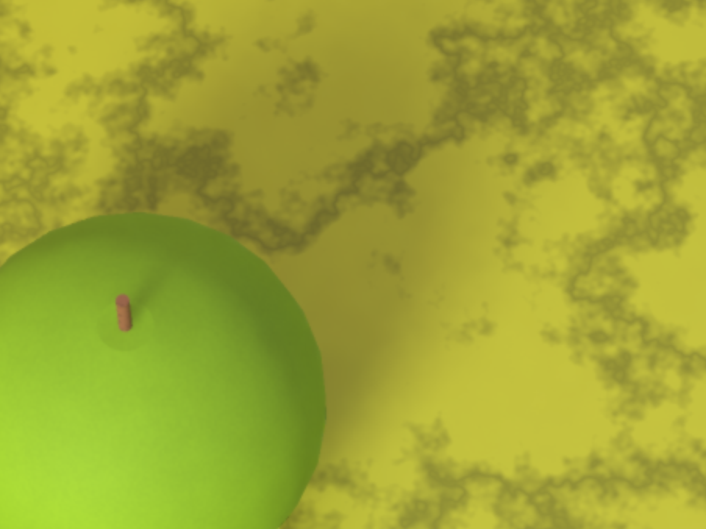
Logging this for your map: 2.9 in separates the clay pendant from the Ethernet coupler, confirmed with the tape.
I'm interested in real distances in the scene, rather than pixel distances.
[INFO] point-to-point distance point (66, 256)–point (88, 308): 0.6 in
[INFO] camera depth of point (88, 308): 30.2 in
